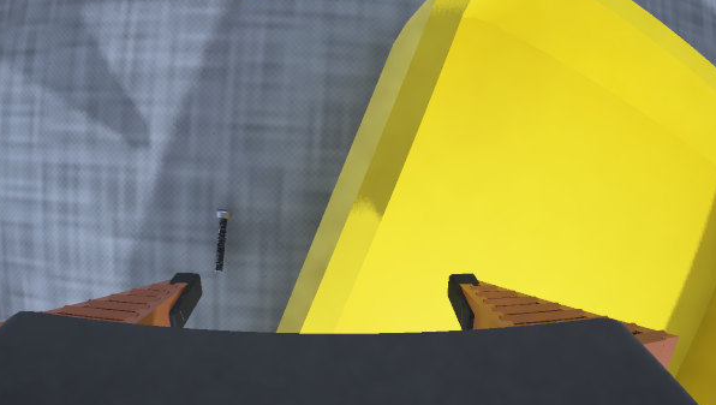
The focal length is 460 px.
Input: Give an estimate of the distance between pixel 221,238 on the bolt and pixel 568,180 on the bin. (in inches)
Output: It comes to 5.3 inches.
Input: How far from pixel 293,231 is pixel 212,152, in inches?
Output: Estimated: 1.6 inches.
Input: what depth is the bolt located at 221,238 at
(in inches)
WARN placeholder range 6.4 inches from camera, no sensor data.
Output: Close to 6.2 inches.
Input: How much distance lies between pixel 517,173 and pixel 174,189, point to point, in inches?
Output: Close to 5 inches.
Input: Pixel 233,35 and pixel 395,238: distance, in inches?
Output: ~3.7 inches
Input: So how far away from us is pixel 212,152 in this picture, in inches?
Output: Depth: 6.2 inches.
